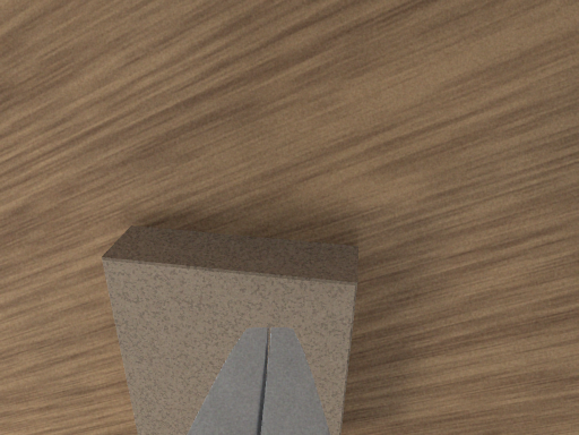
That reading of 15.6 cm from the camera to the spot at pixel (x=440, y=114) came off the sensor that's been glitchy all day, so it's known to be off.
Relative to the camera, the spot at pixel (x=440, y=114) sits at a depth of 15.8 cm.
